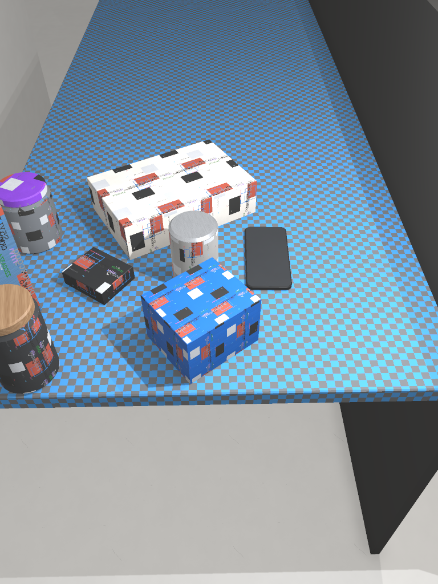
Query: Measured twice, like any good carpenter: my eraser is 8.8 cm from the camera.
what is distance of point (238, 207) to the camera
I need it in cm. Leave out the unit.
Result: 92.1
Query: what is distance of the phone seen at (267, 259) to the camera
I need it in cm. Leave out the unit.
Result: 85.2
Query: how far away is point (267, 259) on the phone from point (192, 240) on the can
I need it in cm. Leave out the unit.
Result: 16.9
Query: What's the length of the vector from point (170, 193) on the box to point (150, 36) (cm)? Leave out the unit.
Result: 92.9
